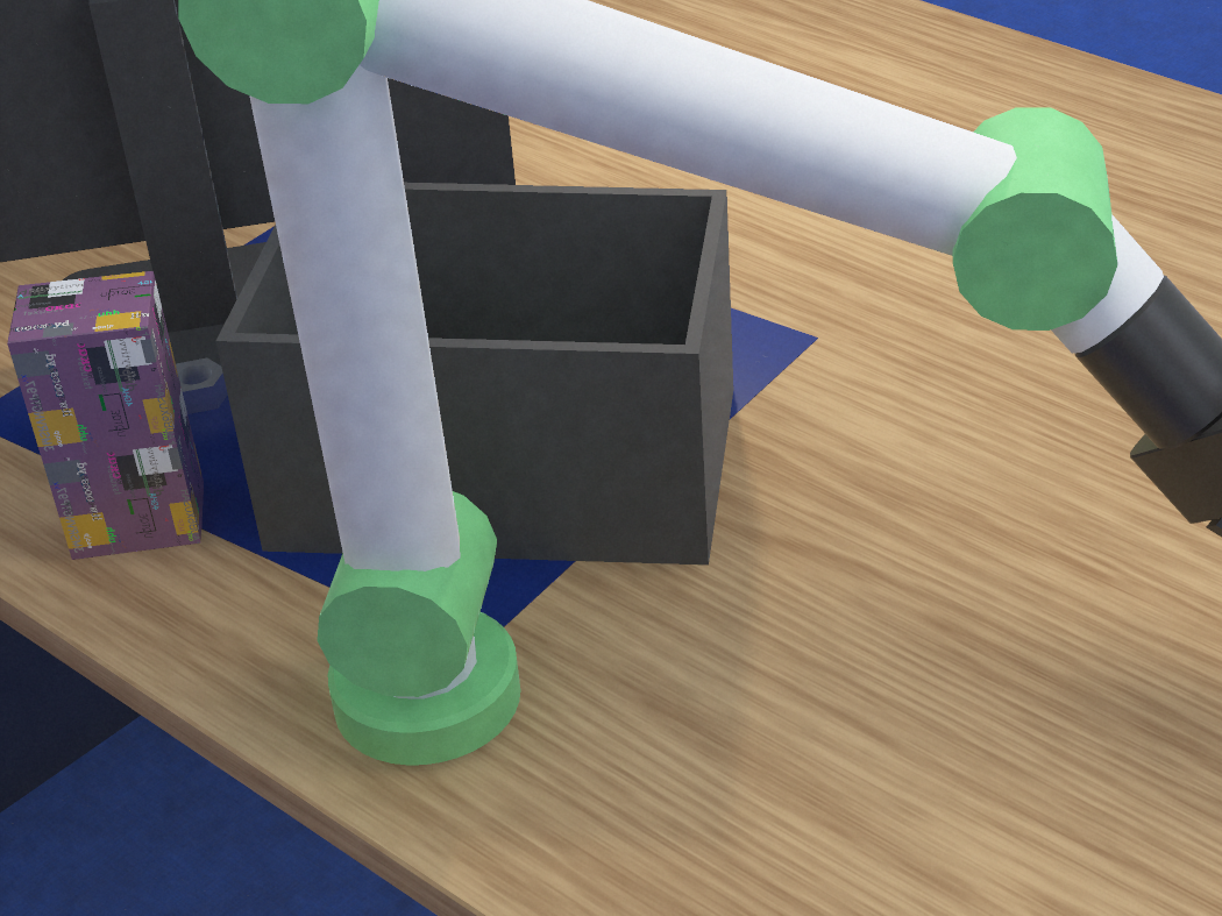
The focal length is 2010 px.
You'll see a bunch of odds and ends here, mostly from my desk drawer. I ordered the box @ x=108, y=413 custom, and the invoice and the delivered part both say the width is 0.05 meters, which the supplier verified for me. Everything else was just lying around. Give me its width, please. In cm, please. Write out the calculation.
Real size ≈ 5.0 cm (from the question)
There's nothing to calculate: the width is 5.0 cm.
